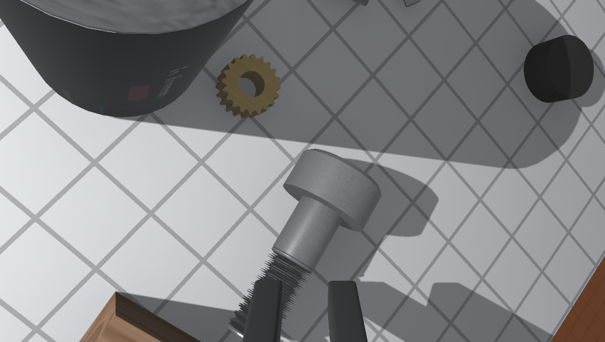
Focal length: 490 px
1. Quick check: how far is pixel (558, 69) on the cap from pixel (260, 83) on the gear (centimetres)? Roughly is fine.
About 16 cm.
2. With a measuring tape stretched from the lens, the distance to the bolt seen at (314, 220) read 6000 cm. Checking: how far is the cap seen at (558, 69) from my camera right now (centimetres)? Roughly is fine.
About 26 cm.
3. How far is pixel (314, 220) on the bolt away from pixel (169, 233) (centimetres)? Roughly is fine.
About 6 cm.
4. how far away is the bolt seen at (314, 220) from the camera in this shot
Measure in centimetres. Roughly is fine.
6000 cm can't be right. It looks like about 19 cm.
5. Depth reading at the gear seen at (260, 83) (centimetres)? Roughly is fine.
About 21 cm.
